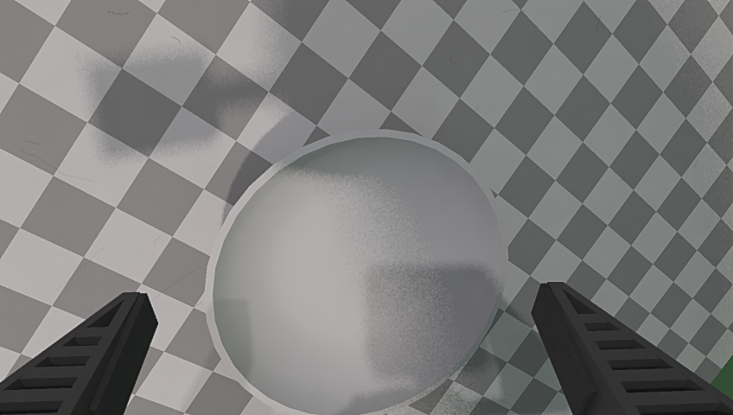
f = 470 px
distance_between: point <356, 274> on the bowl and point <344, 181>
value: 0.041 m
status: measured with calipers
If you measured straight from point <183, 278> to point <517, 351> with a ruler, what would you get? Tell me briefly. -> 0.164 m
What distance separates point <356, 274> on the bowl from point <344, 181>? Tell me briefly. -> 0.041 m
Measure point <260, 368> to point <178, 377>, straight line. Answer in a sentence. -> I get 0.038 m.
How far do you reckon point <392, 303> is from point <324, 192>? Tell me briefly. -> Straight line: 0.06 m.
